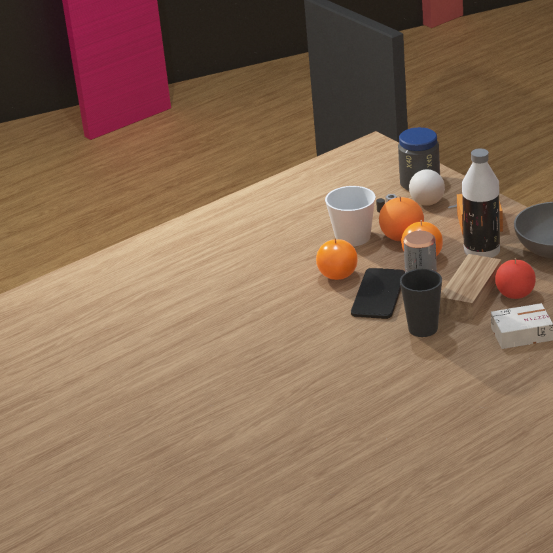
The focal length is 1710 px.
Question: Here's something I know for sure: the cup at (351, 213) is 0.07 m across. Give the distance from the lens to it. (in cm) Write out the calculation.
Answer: Actual size = 7.0 cm (from the question)
Opposite edges: (328, 212), (371, 218)
Size in the image = √((371 − 328)² + (218 − 212)²) = 43 px
Depth = focal length × actual size ÷ size in the image = 1710 × 7.0 ÷ 43 = 278.4 cm
